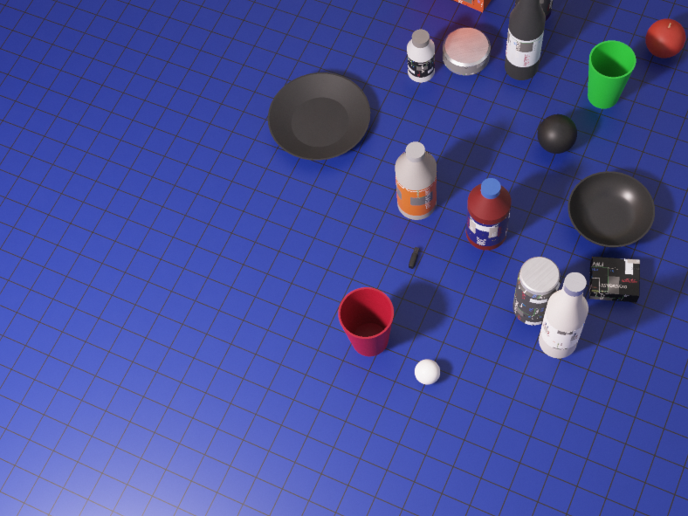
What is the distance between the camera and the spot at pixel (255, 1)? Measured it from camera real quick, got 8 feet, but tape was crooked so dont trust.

Close to 6.7 feet.

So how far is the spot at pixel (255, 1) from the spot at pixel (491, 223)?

It comes to 2.2 feet.

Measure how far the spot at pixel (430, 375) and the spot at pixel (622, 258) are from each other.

Roughly 1.2 feet.

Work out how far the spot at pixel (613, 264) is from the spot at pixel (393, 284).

approx 1.2 feet

